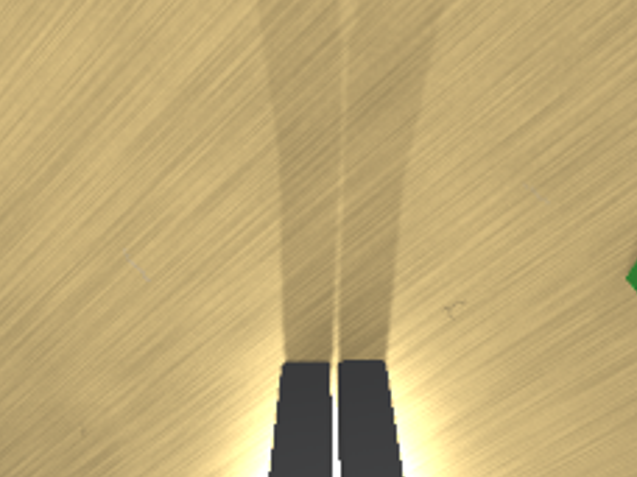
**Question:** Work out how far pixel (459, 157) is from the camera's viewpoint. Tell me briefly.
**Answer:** Maybe 0.085 m.

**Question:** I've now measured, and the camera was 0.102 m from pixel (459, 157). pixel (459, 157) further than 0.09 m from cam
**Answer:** yep

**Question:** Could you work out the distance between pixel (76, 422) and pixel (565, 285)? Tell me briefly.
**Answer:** 0.109 m

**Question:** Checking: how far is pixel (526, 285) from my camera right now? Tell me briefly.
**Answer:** It's 0.113 m away.

